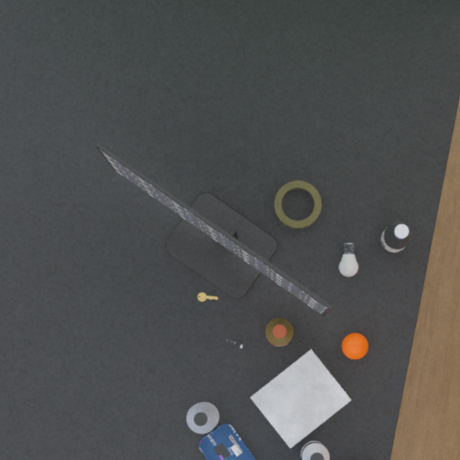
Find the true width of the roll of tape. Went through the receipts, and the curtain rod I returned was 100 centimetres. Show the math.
Distance ≈ 345.3 cm
Edge pixels: (274, 204), (321, 204)
Size in pixels = 321 - 274 = 47 px
Focal length ≈ 1510 px
Physical size = distance × size in pixels / focal length = 345.3 × 47 / 1510 = 10.7 cm
